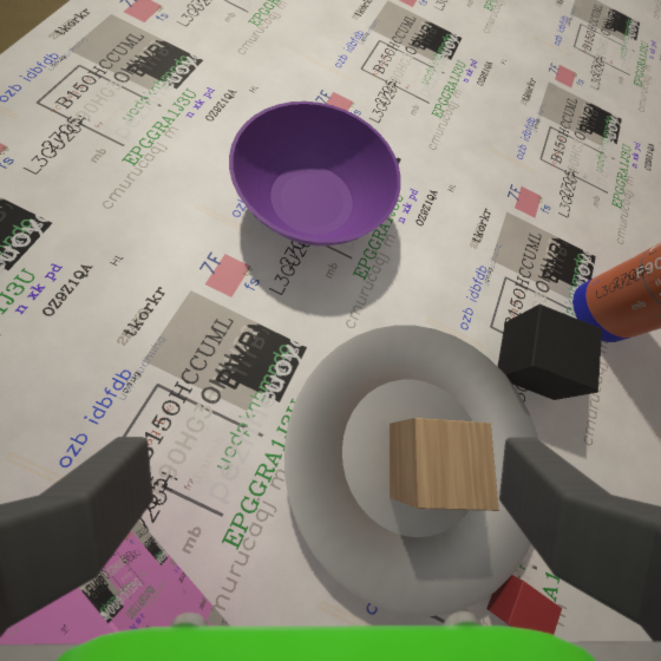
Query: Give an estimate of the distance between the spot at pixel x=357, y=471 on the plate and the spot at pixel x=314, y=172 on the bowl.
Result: 0.252 m
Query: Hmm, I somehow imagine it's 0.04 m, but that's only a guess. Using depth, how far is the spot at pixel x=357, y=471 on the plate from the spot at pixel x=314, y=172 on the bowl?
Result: 0.252 m
